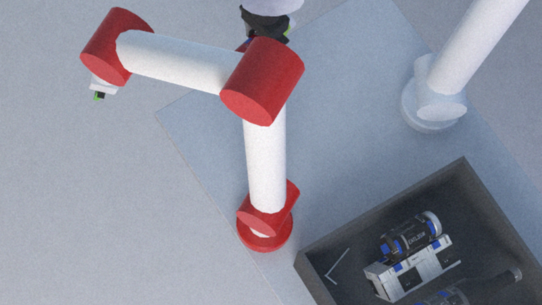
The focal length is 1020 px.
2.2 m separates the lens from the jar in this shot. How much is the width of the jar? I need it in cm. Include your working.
Depth ≈ 220.0 cm (as stated)
Edge pixels: (403, 223), (418, 248)
Span in pixels = √((418 - 403)² + (248 - 223)²) = 29 px
True span = depth × span in pixels / focal length = 220.0 × 29 / 1020 = 6.3 cm
